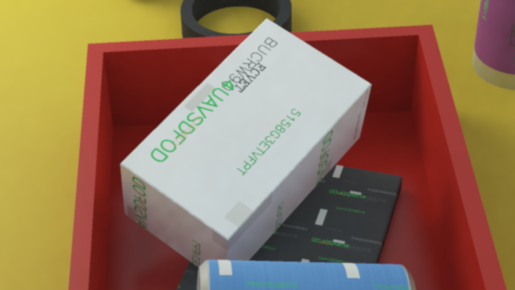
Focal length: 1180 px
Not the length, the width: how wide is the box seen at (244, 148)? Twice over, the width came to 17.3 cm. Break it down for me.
Real span = 17.3 cm (your figure)
Answer: 17.3 cm
